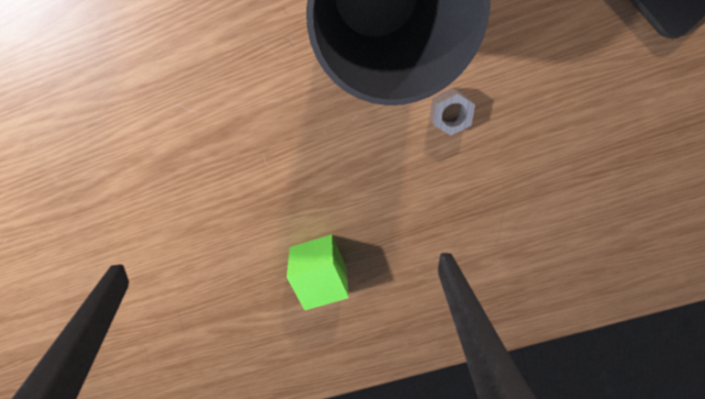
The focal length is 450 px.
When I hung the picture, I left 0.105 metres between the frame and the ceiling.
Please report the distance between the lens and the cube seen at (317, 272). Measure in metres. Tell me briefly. Along the camera's viewing axis, the cube seen at (317, 272) is 0.336 metres out.
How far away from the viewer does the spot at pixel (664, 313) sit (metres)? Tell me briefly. The distance from the camera to the spot at pixel (664, 313) is 1.758 metres.
